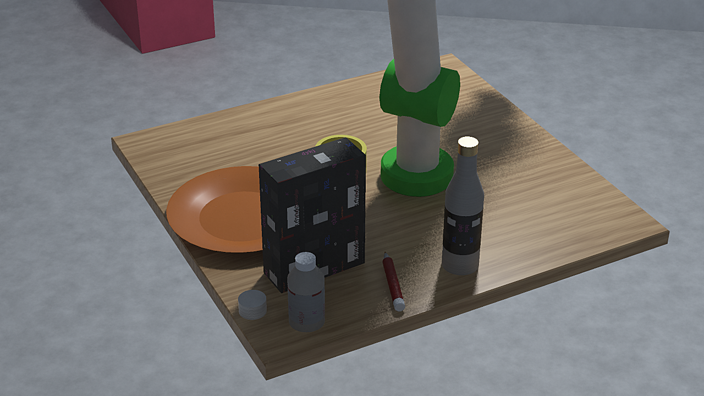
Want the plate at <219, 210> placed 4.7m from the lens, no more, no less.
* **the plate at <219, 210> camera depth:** 2.1m
